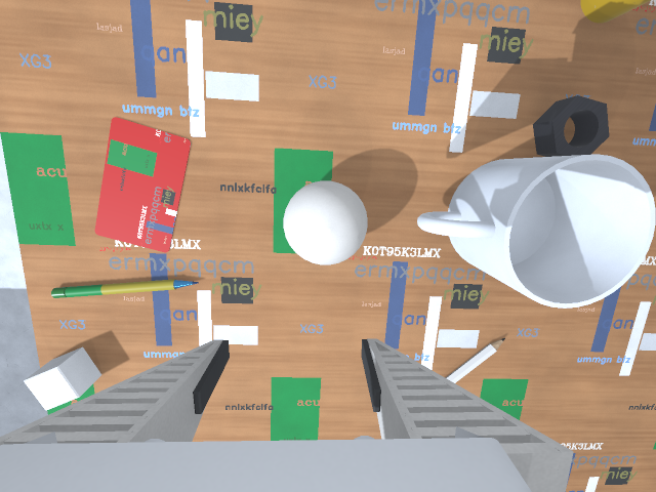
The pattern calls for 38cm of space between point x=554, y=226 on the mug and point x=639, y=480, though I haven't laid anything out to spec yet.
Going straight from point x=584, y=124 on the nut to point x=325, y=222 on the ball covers 21cm.
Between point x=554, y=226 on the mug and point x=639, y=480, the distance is 30cm.
